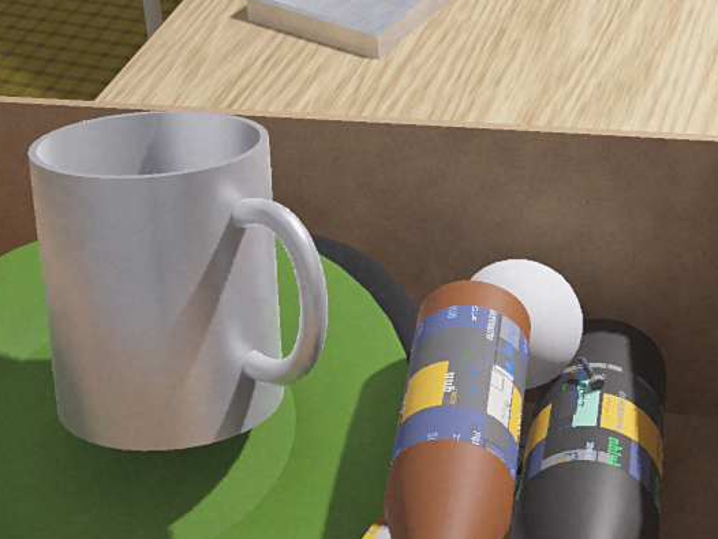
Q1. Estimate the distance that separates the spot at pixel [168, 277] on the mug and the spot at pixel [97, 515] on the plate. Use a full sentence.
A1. As the crow flies, the spot at pixel [168, 277] on the mug to the spot at pixel [97, 515] on the plate is 0.11 m.

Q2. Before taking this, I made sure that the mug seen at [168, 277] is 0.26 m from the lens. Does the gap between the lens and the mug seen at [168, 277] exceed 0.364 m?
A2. No.

